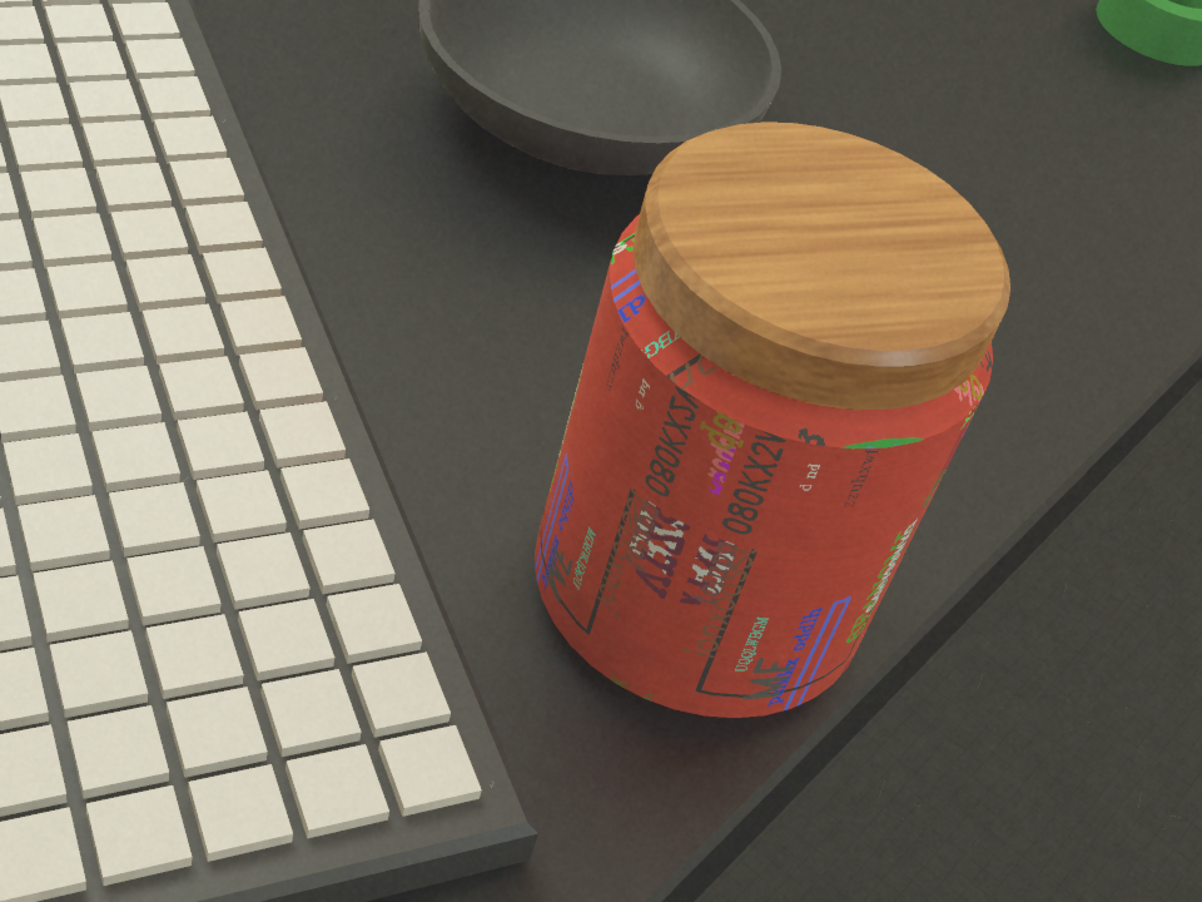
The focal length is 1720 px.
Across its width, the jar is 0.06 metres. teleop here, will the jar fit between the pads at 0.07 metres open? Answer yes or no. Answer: yes
